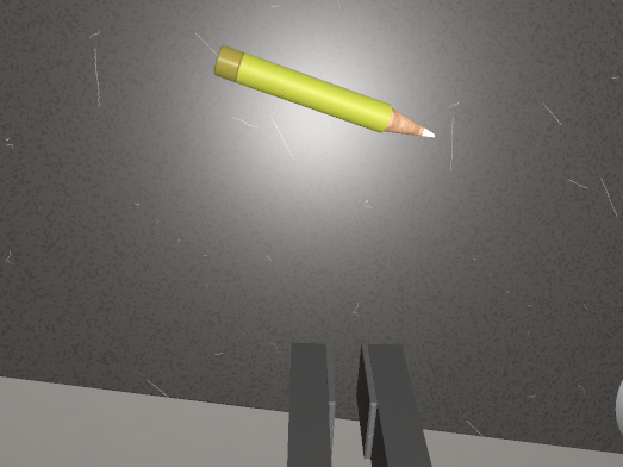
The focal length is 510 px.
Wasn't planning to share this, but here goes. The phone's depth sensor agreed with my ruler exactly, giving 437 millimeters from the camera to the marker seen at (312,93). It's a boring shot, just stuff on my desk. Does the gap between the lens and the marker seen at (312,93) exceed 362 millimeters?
Yep
